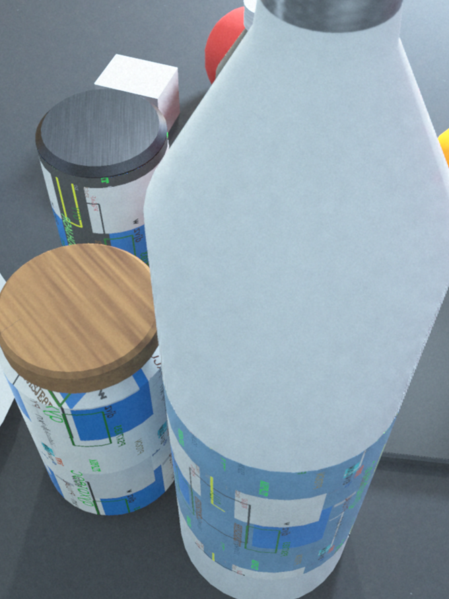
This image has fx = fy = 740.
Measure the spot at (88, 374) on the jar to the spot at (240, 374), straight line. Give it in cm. 10cm
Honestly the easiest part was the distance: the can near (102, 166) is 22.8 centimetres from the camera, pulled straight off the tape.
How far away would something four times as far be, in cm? 91.2cm
